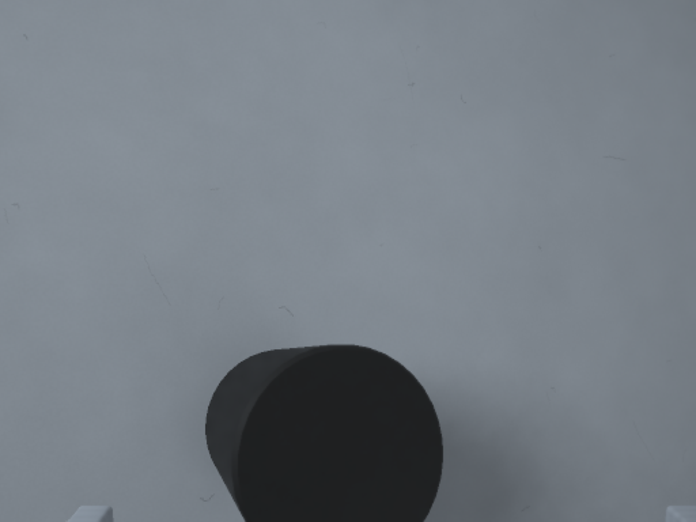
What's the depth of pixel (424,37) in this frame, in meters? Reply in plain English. The range from the camera to pixel (424,37) is 0.215 m.
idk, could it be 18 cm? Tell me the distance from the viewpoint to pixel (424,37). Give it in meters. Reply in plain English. The range from the camera to pixel (424,37) is 0.215 m.
